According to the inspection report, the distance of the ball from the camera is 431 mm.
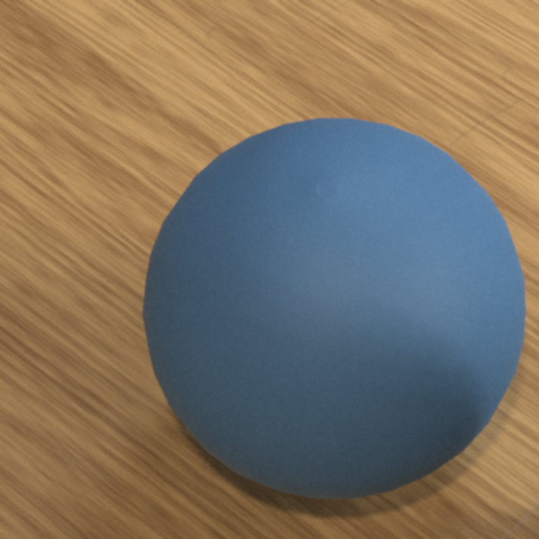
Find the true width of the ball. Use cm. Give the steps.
Depth = 43.1 cm (as stated)
Edges: (142, 308), (524, 308)
Size in pixels = 524 - 142 = 382 px
Focal length: about 1980 px
Physical size = depth * size in pixels / focal length = 43.1 * 382 / 1980 = 8.3 cm
